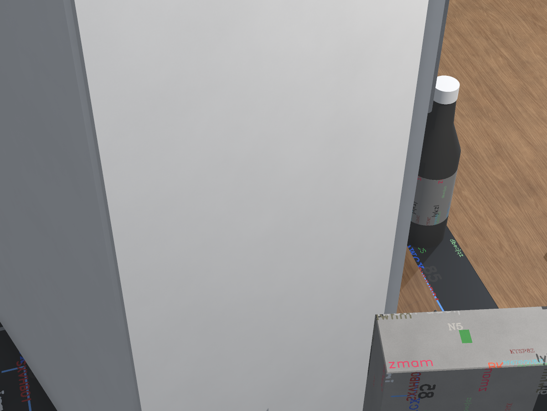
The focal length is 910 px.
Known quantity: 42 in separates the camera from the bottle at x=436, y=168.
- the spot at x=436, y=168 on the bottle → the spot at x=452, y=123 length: 2.2 in.
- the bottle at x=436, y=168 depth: 42 in.
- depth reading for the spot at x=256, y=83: 21.1 in.
